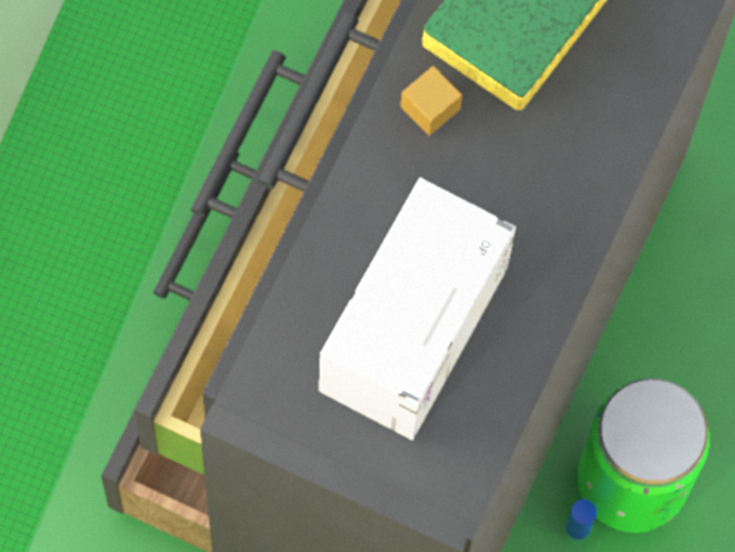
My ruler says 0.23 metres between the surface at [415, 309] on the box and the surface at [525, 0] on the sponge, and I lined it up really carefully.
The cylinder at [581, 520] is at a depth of 2.31 metres.
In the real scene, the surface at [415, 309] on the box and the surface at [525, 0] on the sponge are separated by 0.23 metres, point to point.
